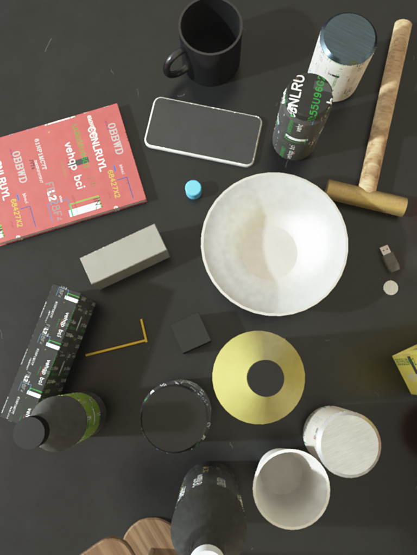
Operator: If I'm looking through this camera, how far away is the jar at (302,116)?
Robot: roughly 68.2 cm
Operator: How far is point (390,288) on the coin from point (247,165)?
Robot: roughly 26.4 cm
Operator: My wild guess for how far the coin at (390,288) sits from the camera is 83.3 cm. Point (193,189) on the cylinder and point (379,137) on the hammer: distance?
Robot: roughly 26.9 cm
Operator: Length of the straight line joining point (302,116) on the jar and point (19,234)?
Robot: roughly 41.2 cm
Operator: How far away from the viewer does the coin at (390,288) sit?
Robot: roughly 78.9 cm
